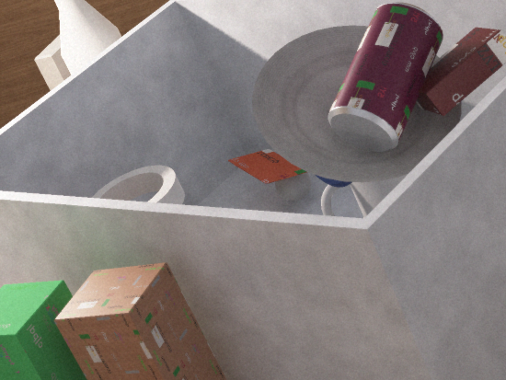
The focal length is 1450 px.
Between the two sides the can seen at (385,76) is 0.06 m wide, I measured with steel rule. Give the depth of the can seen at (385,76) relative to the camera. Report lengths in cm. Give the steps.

Actual span = 6.0 cm (your figure)
Edges: (353, 61), (418, 91)
Span in pixels = √((418 − 353)² + (91 − 61)²) = 72 px
Distance from the camera = focal length × actual span ÷ span in pixels = 1450 × 6.0 ÷ 72 = 120.8 cm
